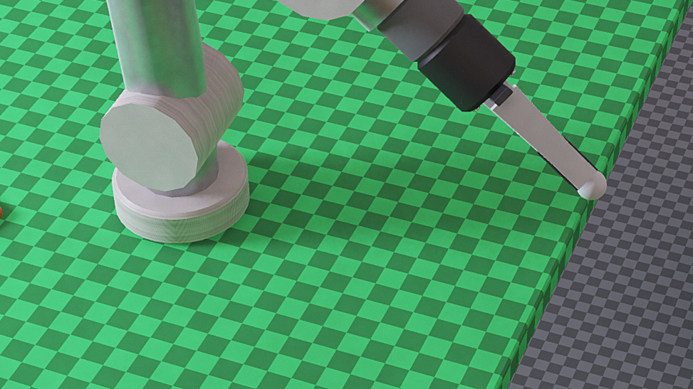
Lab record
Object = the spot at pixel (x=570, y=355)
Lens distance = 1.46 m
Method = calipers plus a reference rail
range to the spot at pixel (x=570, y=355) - 1.46 m
